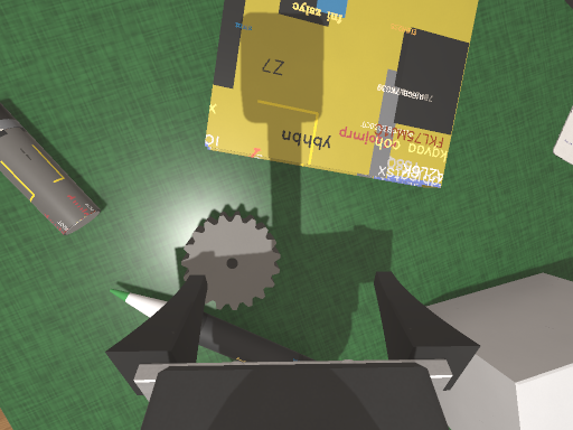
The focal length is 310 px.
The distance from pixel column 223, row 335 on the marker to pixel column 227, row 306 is 1.9 cm.
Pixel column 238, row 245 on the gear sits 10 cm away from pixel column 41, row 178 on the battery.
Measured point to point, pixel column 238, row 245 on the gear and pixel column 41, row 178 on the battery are 10 cm apart.
